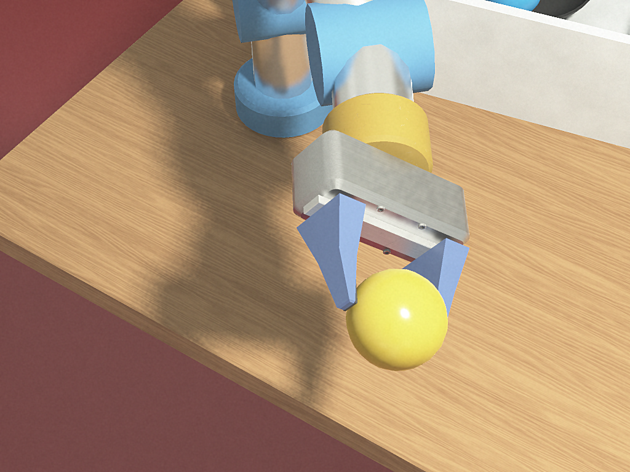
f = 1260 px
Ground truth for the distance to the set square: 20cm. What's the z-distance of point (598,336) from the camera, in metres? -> 1.031 meters
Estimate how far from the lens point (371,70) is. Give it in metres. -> 0.84 meters
